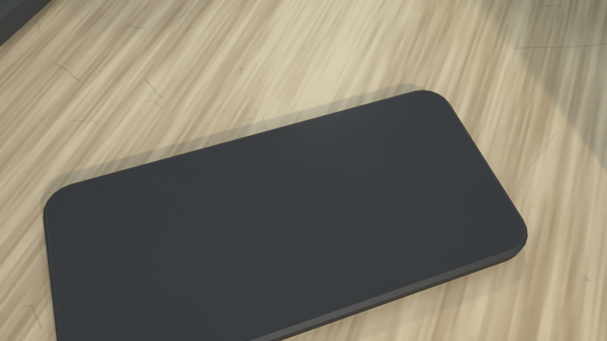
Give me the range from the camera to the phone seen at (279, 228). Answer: 18.8 cm
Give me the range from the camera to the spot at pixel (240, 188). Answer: 19.6 cm
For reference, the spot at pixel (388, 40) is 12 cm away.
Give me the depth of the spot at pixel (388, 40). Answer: 12 cm
